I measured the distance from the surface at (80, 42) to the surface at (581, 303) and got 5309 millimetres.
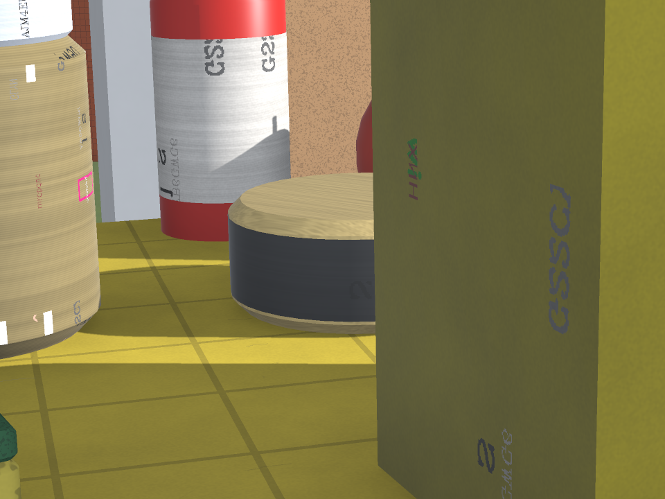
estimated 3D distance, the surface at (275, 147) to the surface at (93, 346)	196 millimetres.
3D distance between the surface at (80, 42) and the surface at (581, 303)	5309 millimetres.
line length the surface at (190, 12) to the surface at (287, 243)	182 millimetres.
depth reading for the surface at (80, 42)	5460 millimetres.
